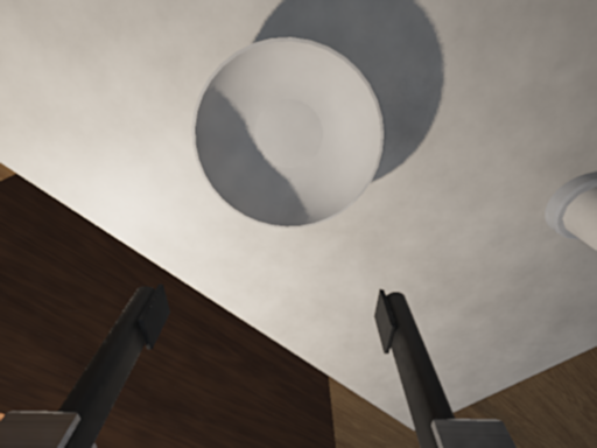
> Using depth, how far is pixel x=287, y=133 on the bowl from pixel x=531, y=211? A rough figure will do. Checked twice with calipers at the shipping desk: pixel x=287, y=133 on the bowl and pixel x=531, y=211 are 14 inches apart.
Straight line: 14 inches.
